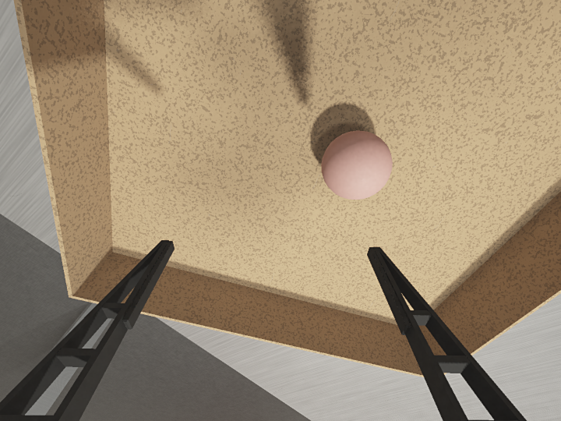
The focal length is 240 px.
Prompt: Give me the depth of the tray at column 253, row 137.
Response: Relative to the camera, the tray at column 253, row 137 sits at a depth of 15.8 cm.

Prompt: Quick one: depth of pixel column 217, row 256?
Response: Along the camera's viewing axis, pixel column 217, row 256 is 21.3 cm out.

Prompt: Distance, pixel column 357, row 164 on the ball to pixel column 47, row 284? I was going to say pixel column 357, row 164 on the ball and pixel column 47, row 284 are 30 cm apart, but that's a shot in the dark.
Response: A straight line from pixel column 357, row 164 on the ball to pixel column 47, row 284 would be 186.1 cm long.

